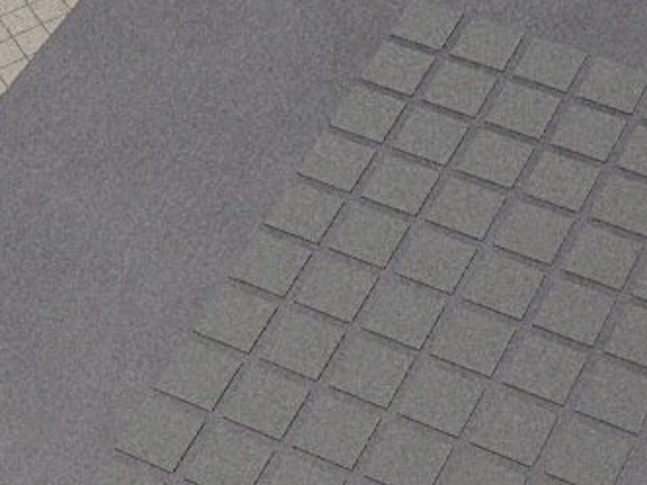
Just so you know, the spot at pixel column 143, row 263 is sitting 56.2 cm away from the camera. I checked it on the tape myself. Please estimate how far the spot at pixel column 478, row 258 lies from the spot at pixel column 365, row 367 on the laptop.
5.4 cm.
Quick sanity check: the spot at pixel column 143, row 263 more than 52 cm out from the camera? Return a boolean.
True
